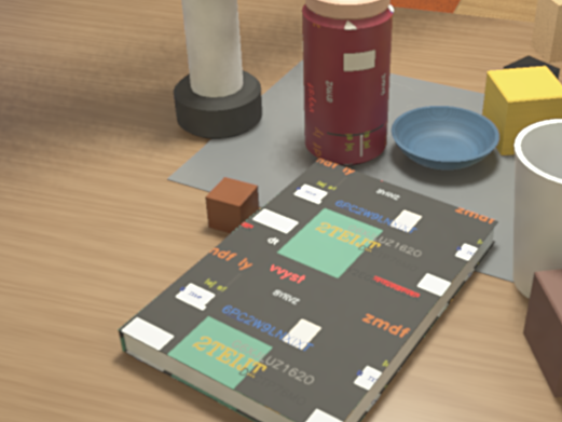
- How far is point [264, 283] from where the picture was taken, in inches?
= 21.4
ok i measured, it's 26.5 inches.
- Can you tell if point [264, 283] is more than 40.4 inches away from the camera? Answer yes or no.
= No
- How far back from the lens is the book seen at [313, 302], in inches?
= 25.7
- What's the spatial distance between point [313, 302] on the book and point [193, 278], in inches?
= 4
